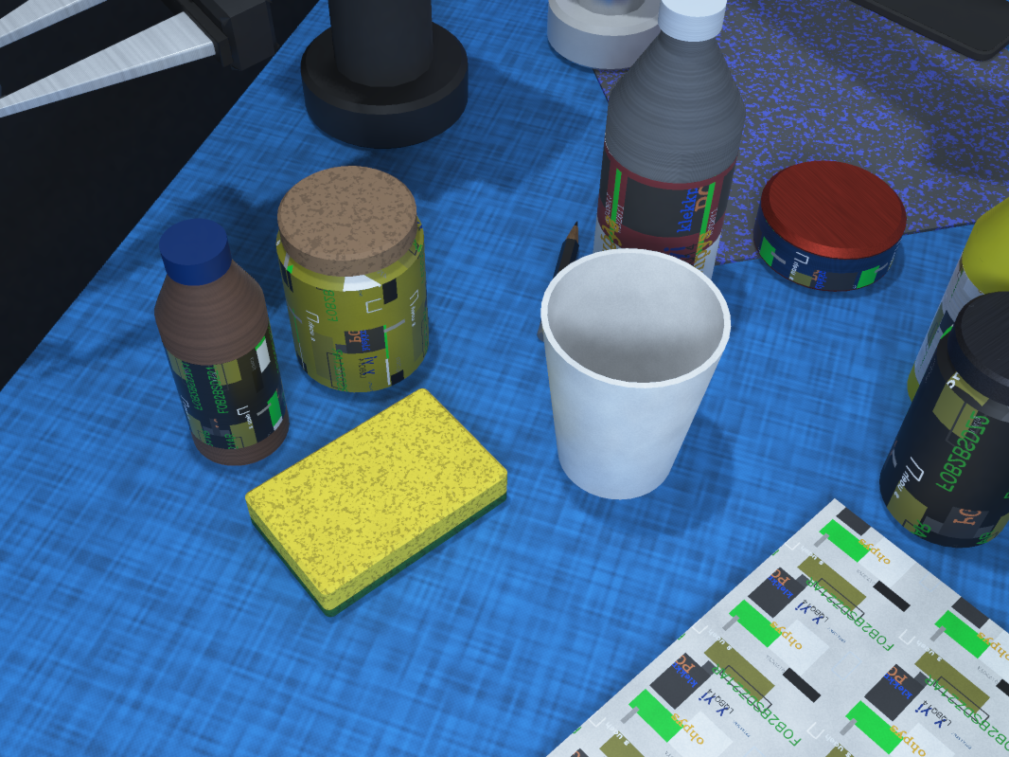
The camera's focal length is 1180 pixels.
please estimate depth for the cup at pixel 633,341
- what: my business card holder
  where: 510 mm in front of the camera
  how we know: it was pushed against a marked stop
604 mm.
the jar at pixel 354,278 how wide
72 mm.
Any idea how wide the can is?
82 mm.
